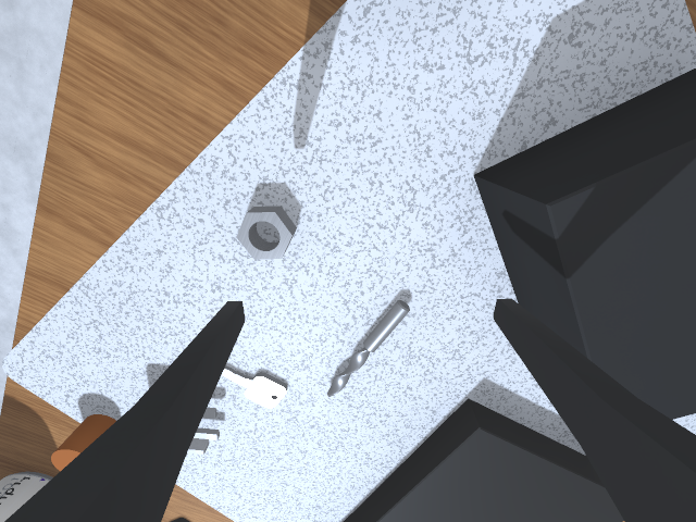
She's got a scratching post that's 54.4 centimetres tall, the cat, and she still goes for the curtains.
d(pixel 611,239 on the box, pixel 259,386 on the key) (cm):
20.9
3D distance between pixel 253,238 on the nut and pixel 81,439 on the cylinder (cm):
20.2
